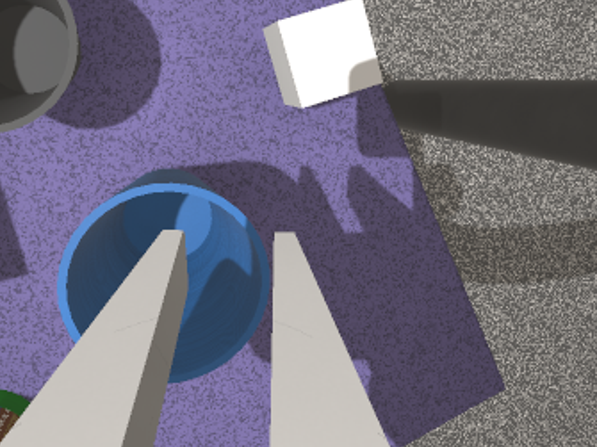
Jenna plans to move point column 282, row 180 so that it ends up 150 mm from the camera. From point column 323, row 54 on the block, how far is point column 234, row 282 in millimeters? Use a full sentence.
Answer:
The distance from point column 323, row 54 on the block to point column 234, row 282 is 109mm.
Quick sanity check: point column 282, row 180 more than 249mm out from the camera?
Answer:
yep
